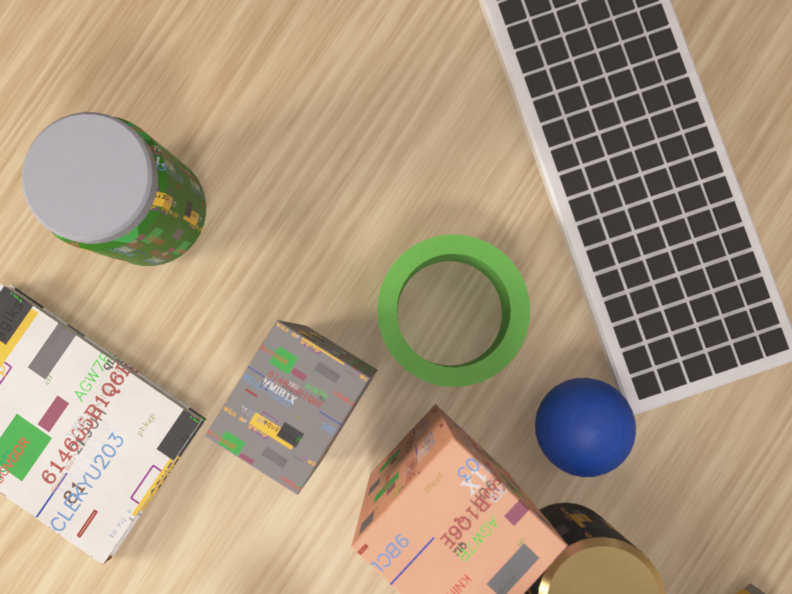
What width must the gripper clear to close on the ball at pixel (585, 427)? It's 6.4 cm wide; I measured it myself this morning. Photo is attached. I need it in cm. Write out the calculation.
Real size ≈ 6.4 cm (as stated)
So the width is 6.4 cm.
